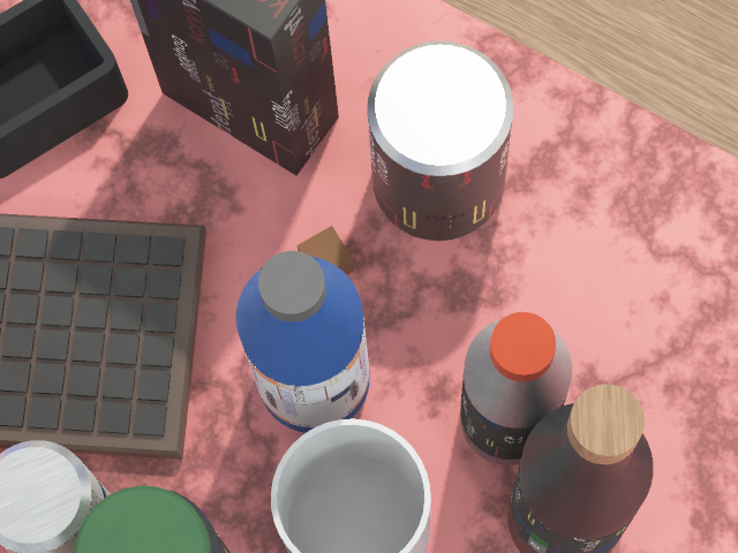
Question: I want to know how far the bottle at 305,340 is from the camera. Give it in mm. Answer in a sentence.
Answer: I'd estimate 832 mm.

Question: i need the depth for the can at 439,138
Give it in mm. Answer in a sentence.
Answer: I'd say 898 mm.

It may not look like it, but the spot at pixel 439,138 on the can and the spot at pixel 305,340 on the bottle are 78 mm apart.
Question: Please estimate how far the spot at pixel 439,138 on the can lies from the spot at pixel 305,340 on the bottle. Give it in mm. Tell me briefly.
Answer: Straight line: 78 mm.

